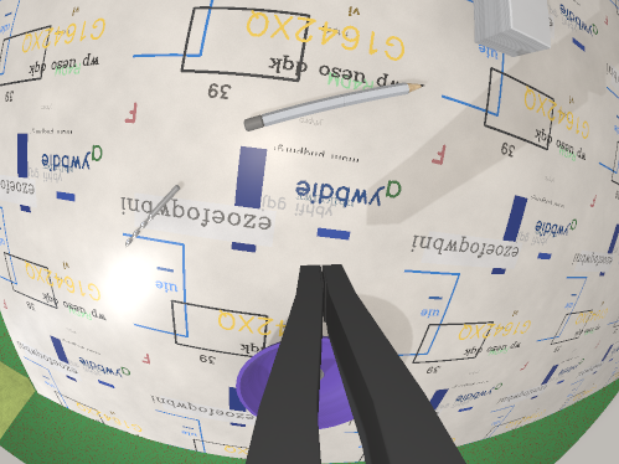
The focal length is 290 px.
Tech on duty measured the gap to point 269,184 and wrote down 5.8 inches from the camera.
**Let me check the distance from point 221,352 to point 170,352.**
1.5 inches

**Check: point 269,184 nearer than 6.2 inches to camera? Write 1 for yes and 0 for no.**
1

